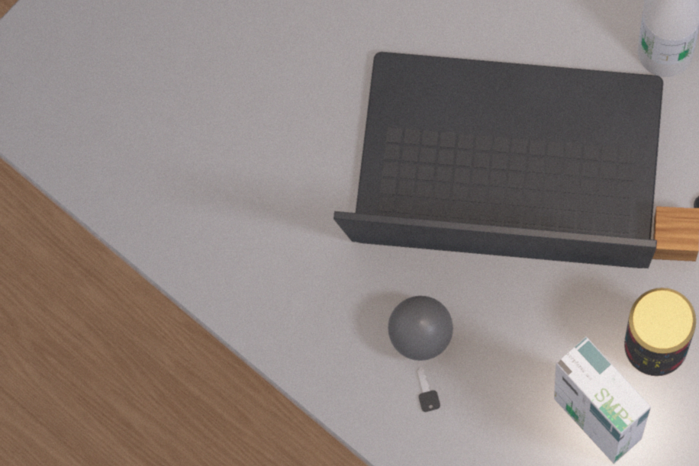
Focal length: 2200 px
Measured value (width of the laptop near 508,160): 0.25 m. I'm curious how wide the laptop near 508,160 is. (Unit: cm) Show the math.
Physical size ~ 25.0 cm (your figure)
Answer: 25.0 cm
